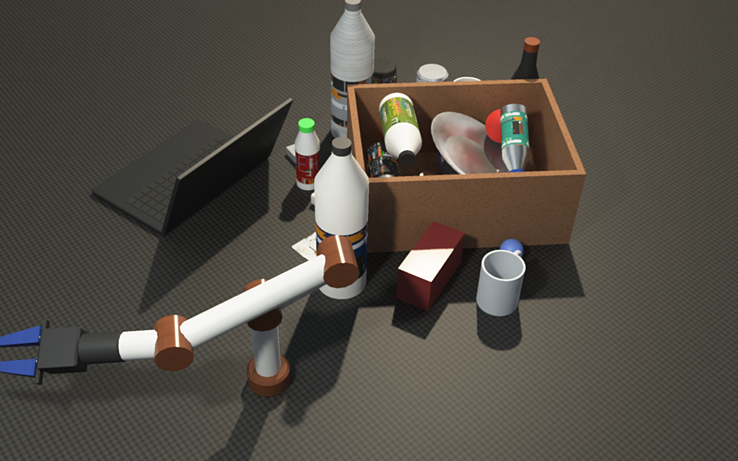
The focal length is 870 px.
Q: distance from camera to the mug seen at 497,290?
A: 4.8 feet or so.
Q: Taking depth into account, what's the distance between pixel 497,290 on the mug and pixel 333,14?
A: ~3.5 feet
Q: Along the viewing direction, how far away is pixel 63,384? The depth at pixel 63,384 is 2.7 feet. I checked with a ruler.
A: That's 2.7 feet.
